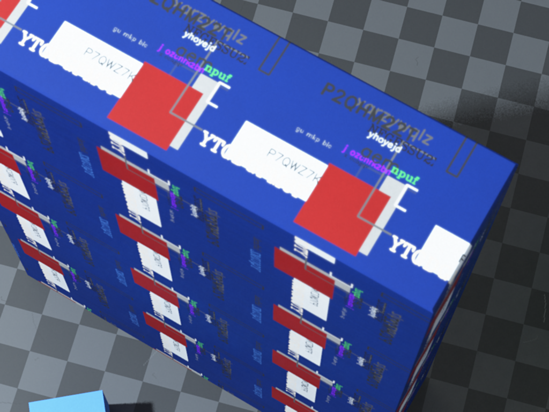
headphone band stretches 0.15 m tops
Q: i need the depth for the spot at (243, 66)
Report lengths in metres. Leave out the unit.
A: 0.47
